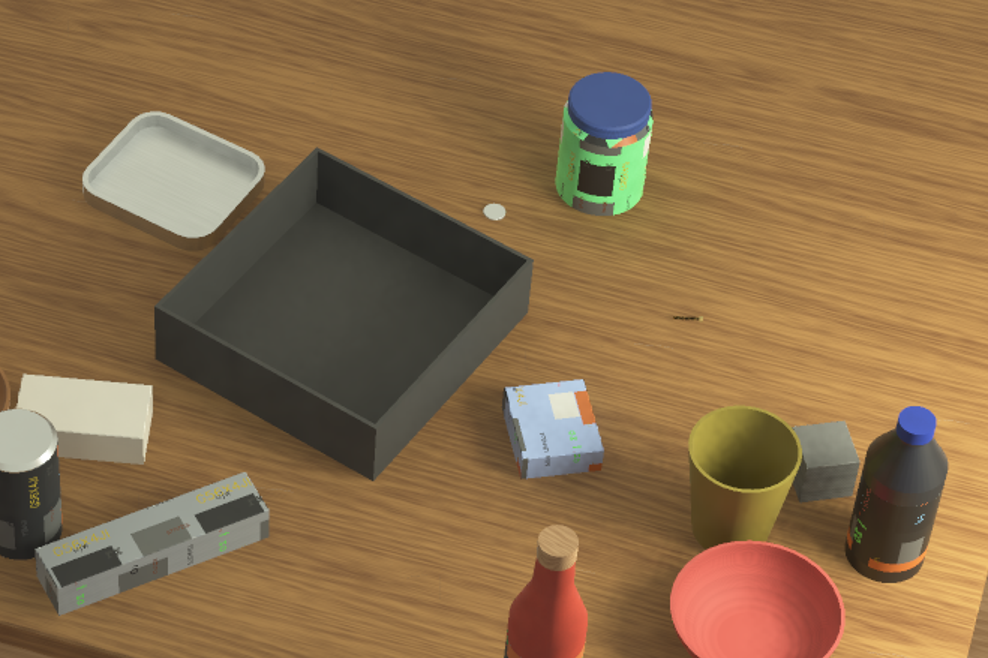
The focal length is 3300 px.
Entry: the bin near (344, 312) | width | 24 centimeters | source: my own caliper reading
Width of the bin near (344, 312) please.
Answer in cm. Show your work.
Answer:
Physical size = 24.0 cm (as stated)
There's nothing to calculate: the width is 24.0 cm.
